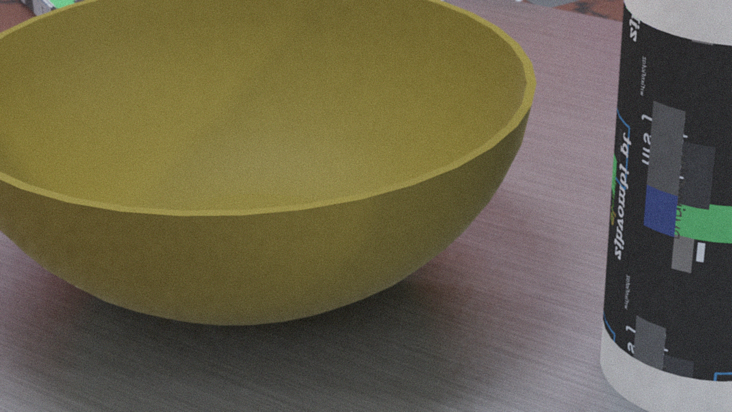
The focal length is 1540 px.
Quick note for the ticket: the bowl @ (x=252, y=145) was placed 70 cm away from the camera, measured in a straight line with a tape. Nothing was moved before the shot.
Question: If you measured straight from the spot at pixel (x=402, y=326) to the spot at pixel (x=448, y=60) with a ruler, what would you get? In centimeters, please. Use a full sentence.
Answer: As the crow flies, the spot at pixel (x=402, y=326) to the spot at pixel (x=448, y=60) is 13.7 cm.

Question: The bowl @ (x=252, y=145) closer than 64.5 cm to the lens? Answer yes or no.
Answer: No.

